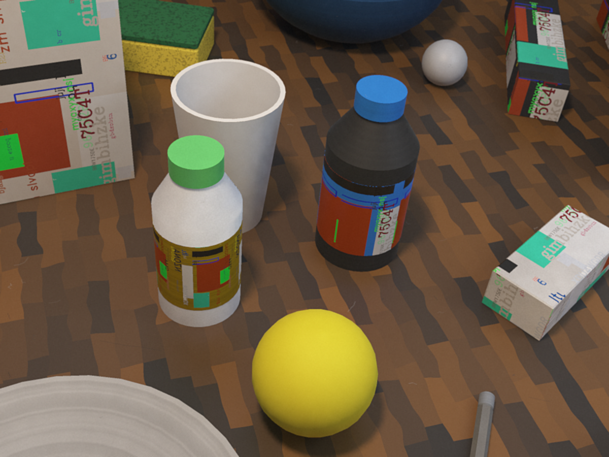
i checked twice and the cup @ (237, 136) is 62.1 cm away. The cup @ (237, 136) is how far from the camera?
62.1 cm
